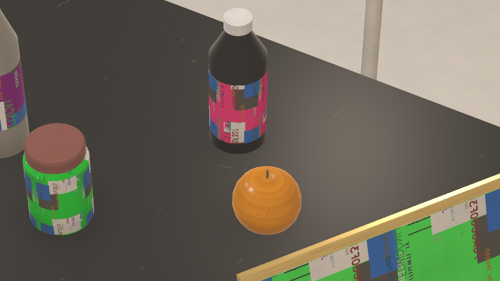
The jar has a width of 0.07 metres.
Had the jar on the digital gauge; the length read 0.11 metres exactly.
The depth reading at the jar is 1.38 metres.
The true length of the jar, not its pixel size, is 0.11 metres.
